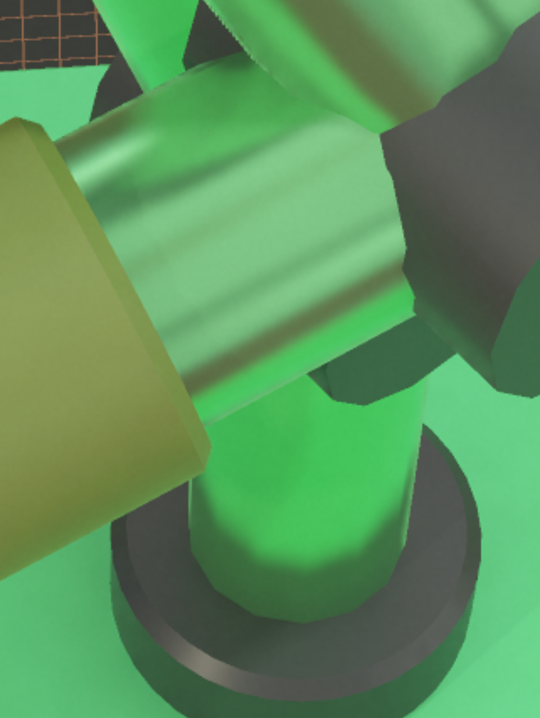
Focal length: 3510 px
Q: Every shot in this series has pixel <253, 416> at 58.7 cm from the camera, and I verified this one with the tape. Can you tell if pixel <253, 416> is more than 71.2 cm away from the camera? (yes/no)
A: no
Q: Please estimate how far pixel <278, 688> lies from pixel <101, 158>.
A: 22.7 cm
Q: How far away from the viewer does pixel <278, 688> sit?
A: 63.7 cm
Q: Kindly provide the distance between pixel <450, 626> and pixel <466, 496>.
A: 2.7 cm
